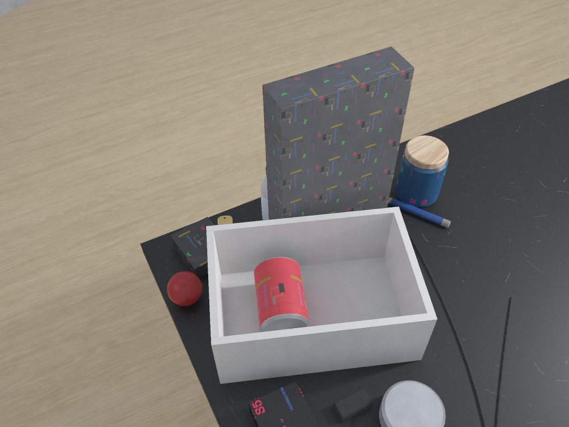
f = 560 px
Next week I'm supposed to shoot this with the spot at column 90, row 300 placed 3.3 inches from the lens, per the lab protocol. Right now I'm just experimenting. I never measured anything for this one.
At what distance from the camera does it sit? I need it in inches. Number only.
69.9
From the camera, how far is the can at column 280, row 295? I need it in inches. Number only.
32.2
